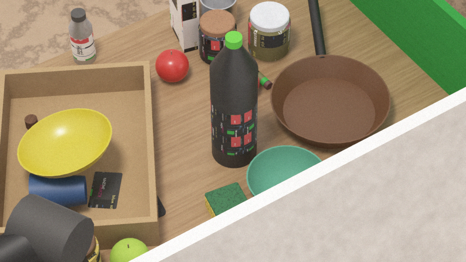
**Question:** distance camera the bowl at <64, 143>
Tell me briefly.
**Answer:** It's about 2.04 m away.

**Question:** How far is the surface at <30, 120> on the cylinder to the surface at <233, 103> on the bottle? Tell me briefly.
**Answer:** Close to 0.45 m.

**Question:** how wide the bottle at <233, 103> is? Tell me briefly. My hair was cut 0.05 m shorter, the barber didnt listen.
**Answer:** Around 0.09 m, I'd say.

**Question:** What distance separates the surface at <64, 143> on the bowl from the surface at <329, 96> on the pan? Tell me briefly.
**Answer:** approx 0.55 m

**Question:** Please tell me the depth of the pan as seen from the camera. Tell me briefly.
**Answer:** 2.19 m, roughly.

